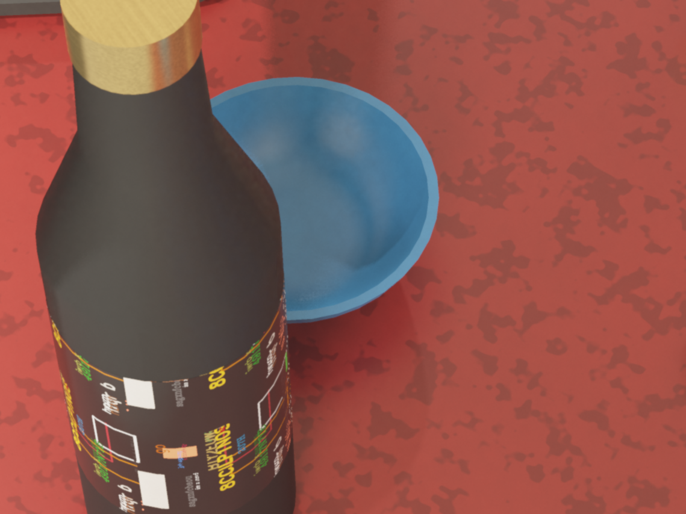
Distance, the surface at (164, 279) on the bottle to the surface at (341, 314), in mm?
155
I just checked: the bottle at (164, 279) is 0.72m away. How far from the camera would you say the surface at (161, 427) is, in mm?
772
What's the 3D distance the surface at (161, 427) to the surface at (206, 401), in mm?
17
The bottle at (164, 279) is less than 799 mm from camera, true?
yes
